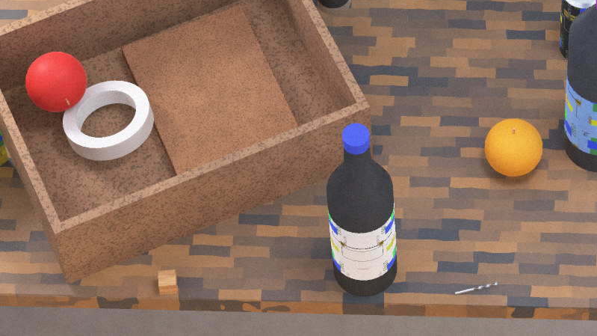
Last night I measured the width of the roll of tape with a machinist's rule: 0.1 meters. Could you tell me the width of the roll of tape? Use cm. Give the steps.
True size ≈ 10.0 cm (as stated)
So the width is 10.0 cm.
